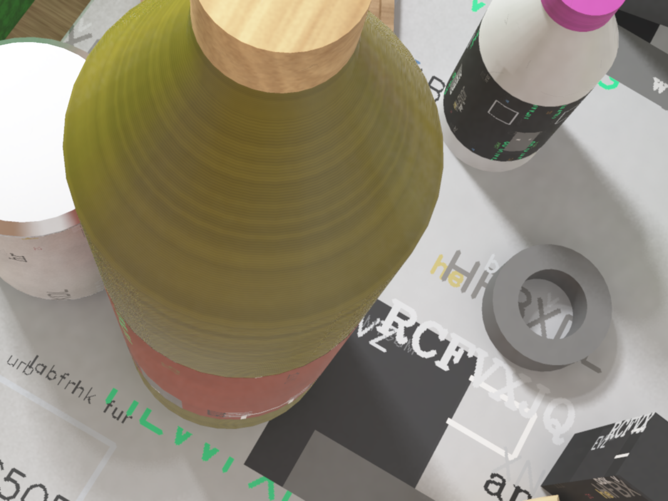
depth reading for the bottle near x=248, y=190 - 203 millimetres
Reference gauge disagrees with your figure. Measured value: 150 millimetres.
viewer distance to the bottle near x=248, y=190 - 150 millimetres
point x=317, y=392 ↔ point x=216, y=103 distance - 214 millimetres
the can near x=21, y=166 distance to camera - 268 millimetres
